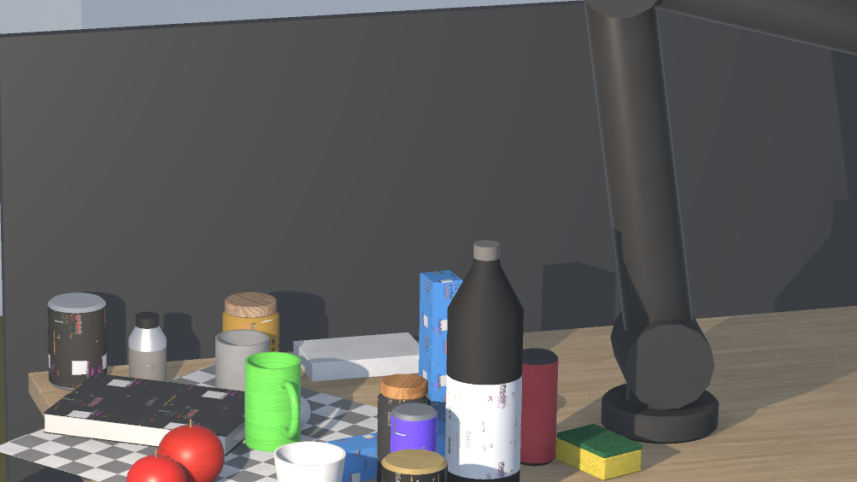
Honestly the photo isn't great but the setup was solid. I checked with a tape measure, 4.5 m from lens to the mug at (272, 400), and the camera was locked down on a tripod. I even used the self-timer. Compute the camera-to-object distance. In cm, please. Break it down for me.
Distance ≈ 450.0 cm, as given
Answer: 450.0 cm
